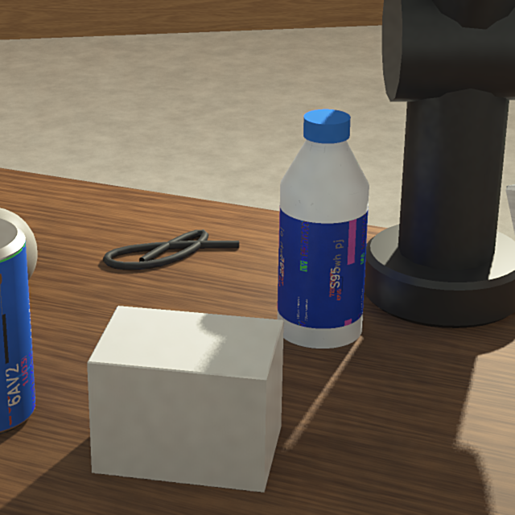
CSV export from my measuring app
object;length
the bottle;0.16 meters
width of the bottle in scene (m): 0.057
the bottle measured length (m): 0.16
